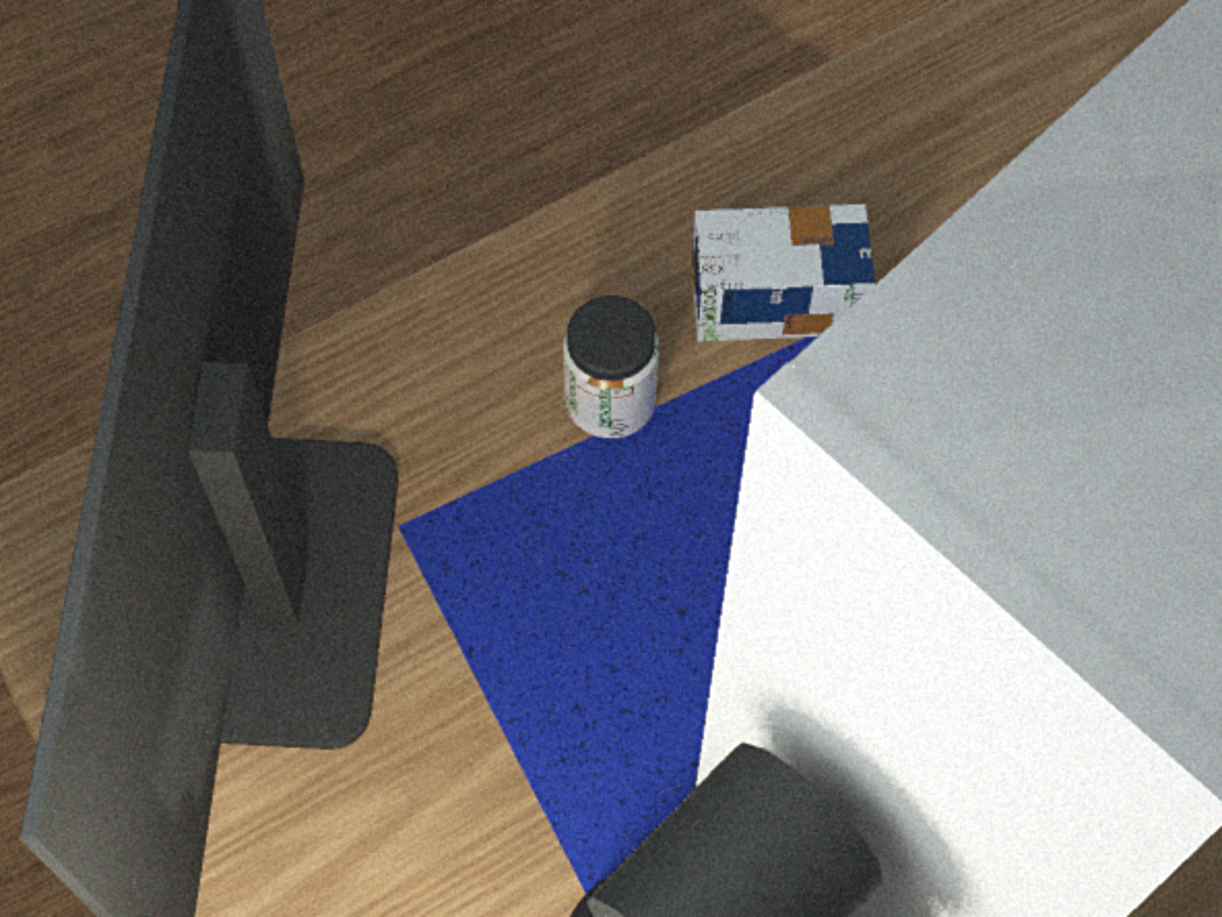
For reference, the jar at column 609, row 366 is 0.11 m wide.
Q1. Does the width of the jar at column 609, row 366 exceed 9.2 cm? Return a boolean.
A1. True

